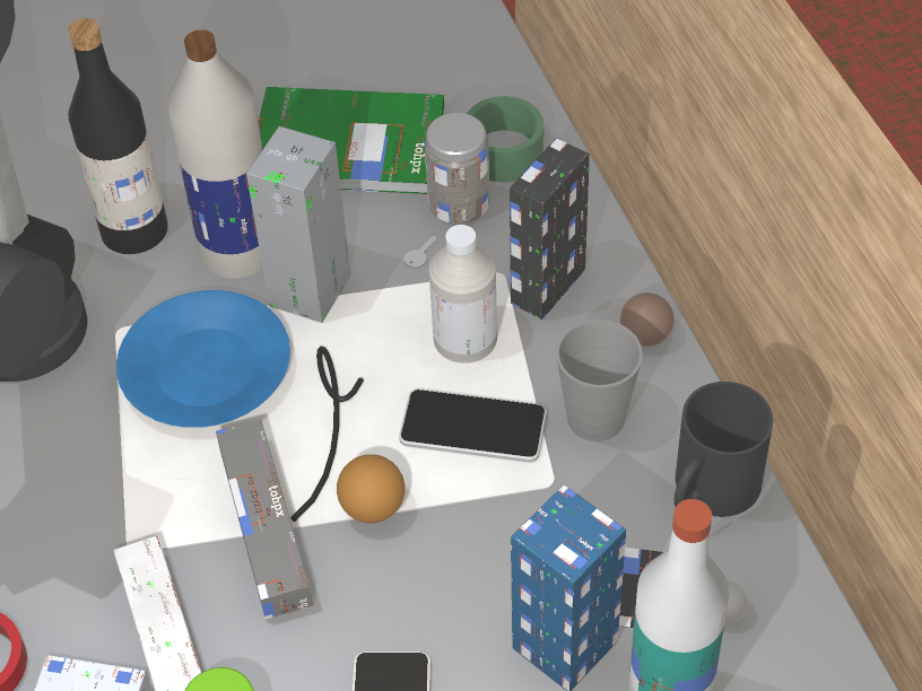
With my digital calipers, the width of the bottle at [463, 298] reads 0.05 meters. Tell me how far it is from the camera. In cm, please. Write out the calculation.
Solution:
True size = 5.0 cm (as stated)
Edges: (431, 295), (495, 293)
Size in the image = √((495 − 431)² + (295 − 293)²) = 64 px
Focal length ≈ 1780 px
Depth = focal length × true size ÷ size in the image = 1780 × 5.0 ÷ 64 = 139.1 cm
